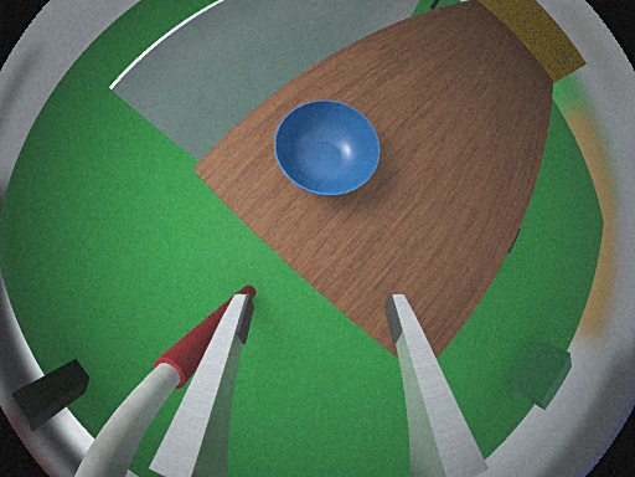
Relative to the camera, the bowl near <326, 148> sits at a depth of 423 millimetres.
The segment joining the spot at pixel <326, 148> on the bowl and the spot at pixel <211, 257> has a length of 1139 millimetres.
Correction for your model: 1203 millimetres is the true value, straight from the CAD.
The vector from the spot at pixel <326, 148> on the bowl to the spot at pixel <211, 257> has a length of 1203 millimetres.
